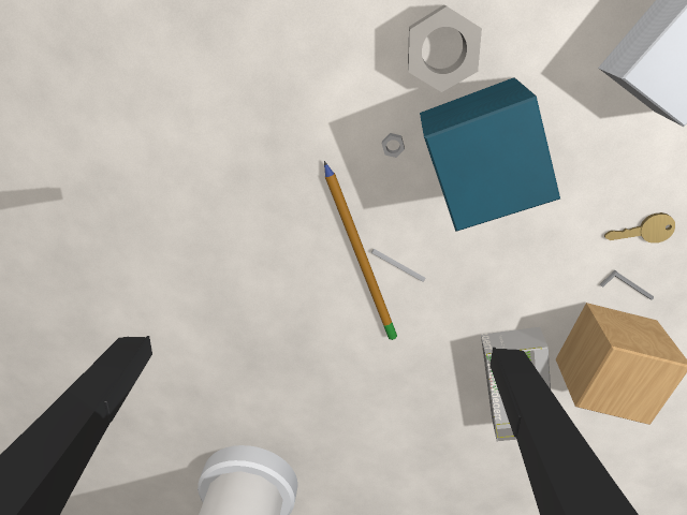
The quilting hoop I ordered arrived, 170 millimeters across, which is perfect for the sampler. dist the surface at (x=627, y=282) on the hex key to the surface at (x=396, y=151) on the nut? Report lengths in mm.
186
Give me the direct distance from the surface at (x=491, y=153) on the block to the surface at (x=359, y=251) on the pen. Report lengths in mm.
123
